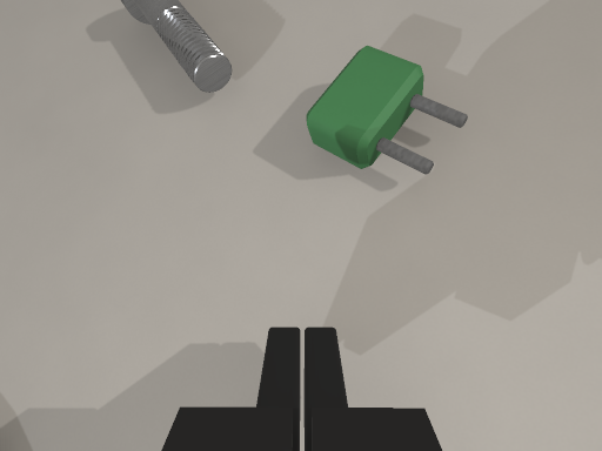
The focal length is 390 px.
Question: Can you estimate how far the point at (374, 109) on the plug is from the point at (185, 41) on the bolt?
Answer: 79 millimetres

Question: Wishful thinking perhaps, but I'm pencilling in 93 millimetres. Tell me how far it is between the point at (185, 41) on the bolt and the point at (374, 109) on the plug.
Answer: 79 millimetres

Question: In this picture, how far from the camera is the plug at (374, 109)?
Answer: 119 millimetres

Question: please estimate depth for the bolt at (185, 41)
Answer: 147 millimetres

